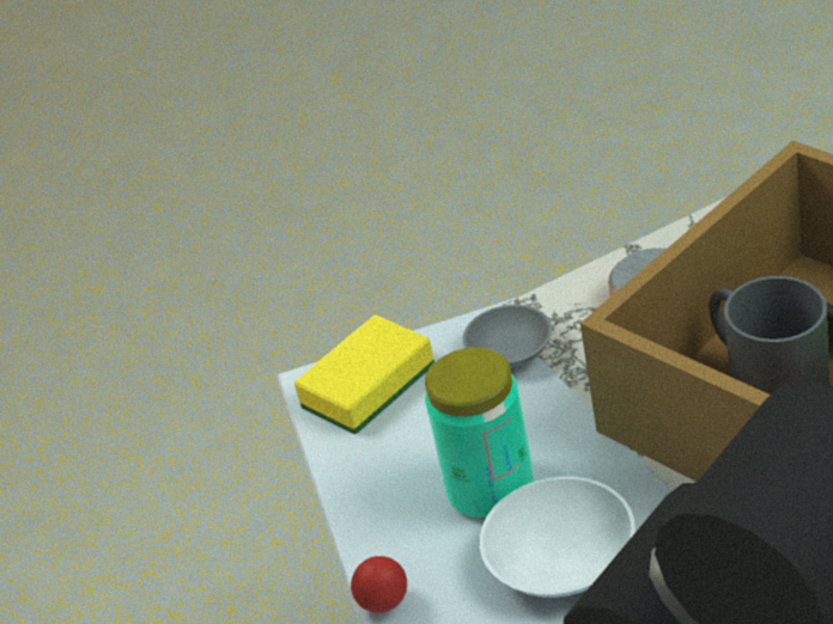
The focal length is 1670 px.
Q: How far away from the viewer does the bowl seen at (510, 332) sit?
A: Approx. 1.51 m
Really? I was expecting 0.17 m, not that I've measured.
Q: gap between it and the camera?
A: Approx. 1.51 m
